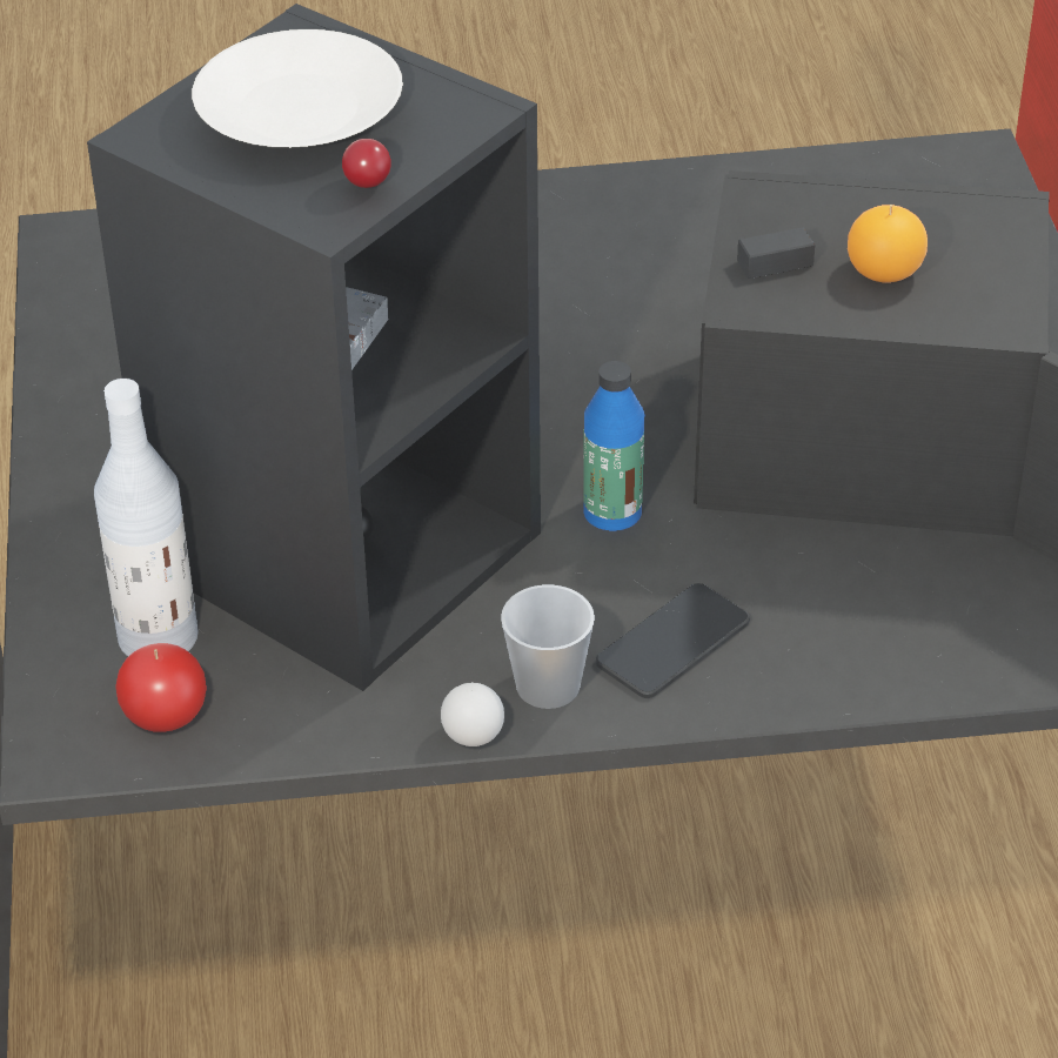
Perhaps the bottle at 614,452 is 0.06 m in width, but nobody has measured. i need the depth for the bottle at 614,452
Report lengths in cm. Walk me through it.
Physical size ≈ 5.5 cm
Edge pixels: (585, 445), (644, 446)
Size in pixels = √((644 - 585)² + (446 - 445)²) = 59 px
Focal length ≈ 2640 px
Depth = focal length · physical size / size in pixels = 2640 · 5.5 / 59 = 246.1 cm
